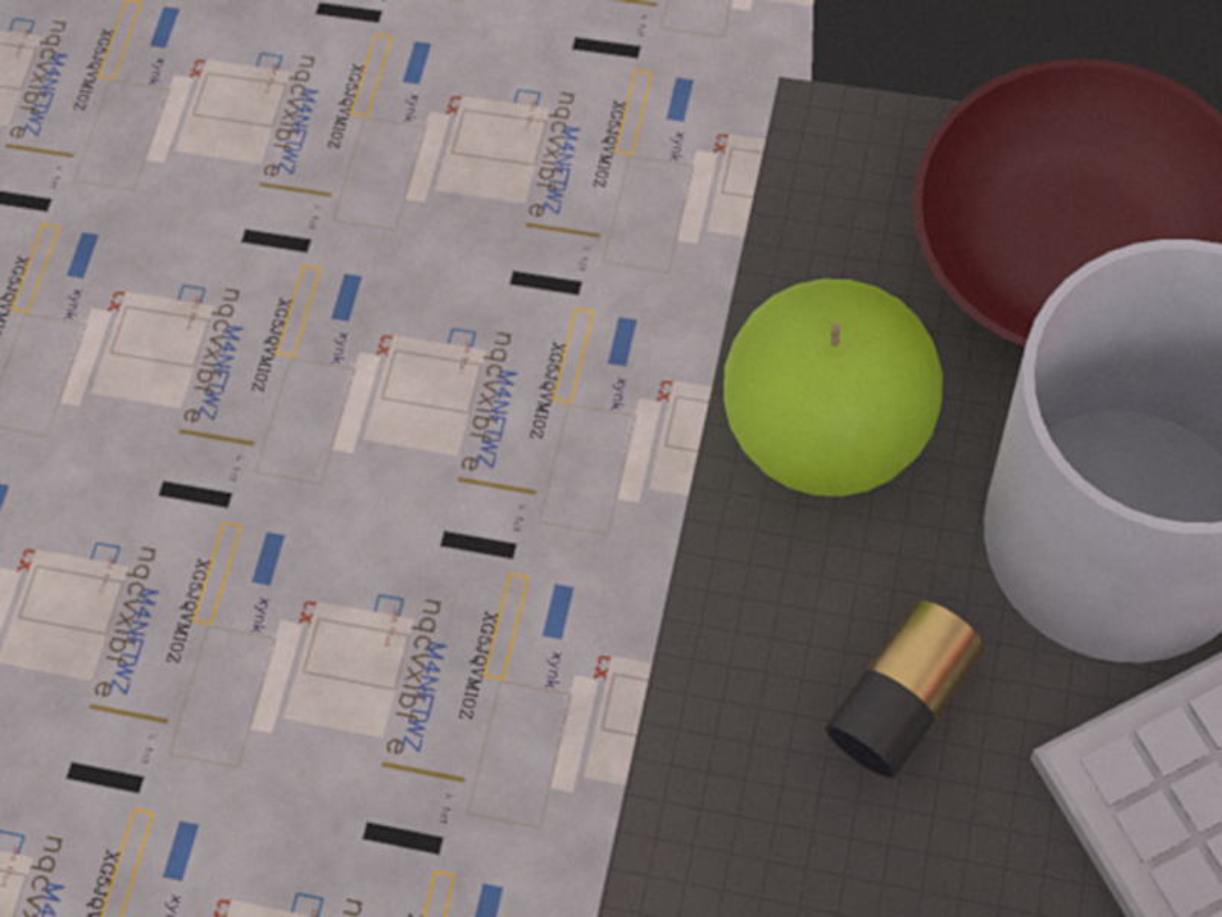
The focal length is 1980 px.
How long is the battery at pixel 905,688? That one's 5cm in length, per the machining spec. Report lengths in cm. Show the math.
Physical size = 5.0 cm, as given
So the length is 5.0 cm.
